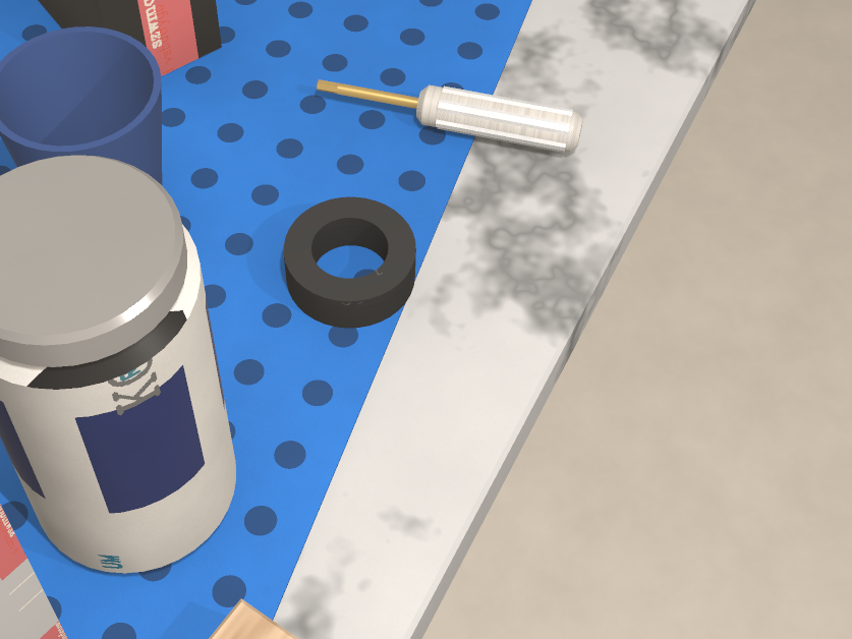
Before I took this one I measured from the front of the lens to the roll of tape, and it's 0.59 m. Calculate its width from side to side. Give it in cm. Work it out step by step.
Distance = 59.0 cm (from the question)
Endpoints: (285, 263), (414, 263)
Apparent span = 414 − 285 = 129 px
Focal length ≈ 1310 px
True span = distance × apparent span / focal length = 59.0 × 129 / 1310 = 5.8 cm
